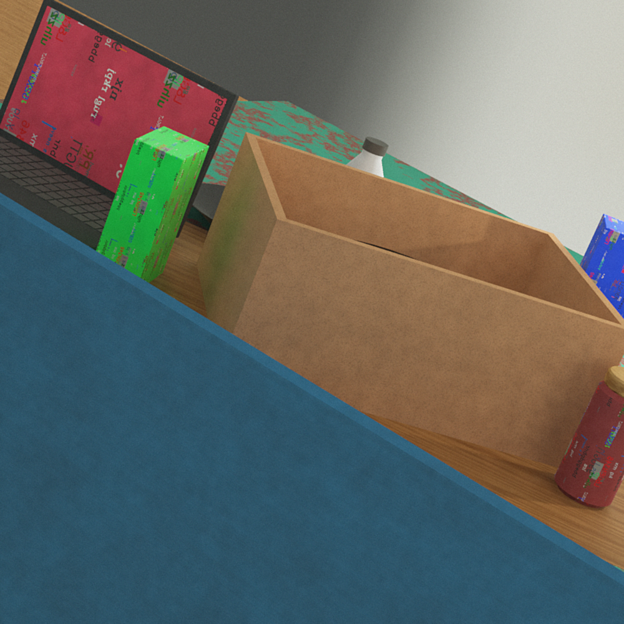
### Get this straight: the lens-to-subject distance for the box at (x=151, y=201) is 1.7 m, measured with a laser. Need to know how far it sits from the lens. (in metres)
1.7 m

